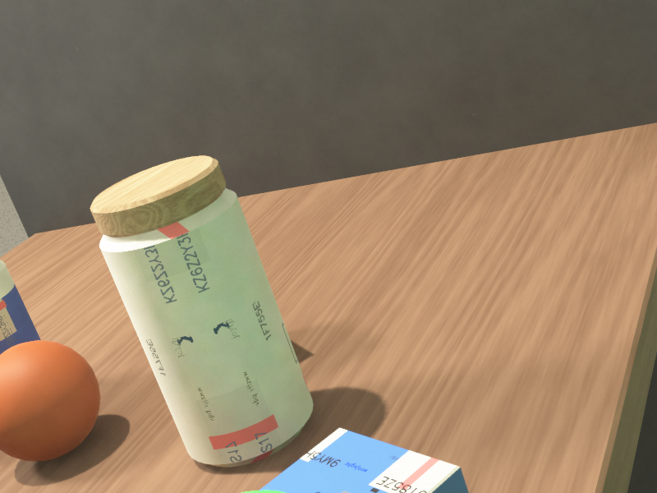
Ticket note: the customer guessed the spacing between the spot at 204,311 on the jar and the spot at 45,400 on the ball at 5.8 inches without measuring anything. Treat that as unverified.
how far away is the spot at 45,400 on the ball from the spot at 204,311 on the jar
5 inches
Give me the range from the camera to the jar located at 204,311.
17.5 inches
